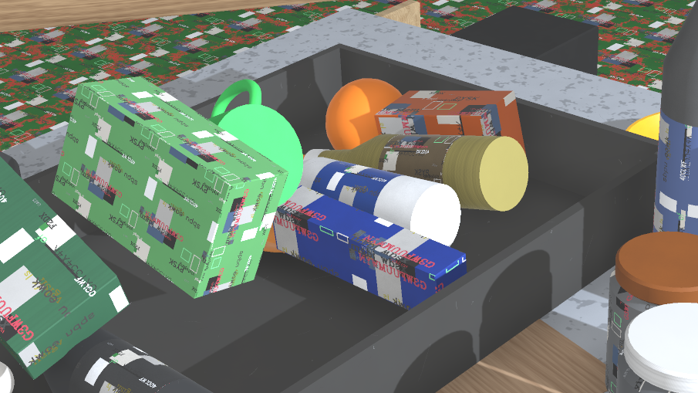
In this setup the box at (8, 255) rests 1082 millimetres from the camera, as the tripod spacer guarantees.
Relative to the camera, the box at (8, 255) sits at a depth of 1082 millimetres.
